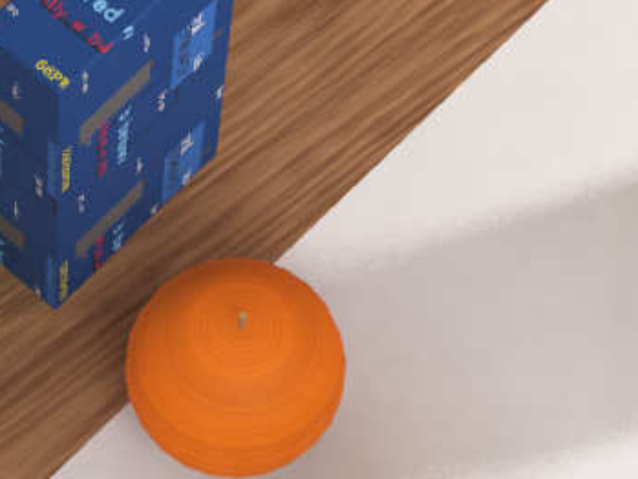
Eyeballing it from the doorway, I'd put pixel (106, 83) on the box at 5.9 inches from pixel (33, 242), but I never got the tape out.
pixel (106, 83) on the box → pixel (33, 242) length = 4.5 inches
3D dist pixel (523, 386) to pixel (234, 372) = 5.6 inches
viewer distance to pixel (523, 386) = 51.5 inches
